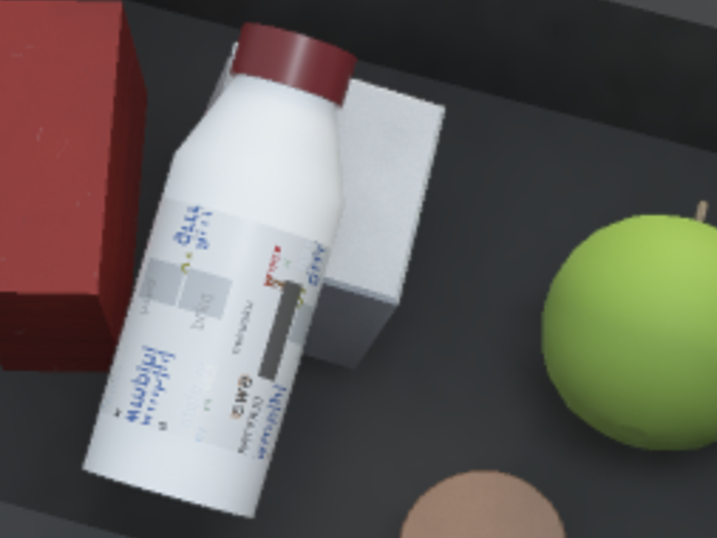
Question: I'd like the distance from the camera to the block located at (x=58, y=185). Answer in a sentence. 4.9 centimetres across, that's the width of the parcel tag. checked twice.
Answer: The z-distance from the camera to the block located at (x=58, y=185) is 87.6 centimetres.

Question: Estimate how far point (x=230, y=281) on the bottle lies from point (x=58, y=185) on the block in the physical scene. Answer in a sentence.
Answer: A straight line from point (x=58, y=185) on the block to point (x=230, y=281) on the bottle would be 9.2 centimetres long.

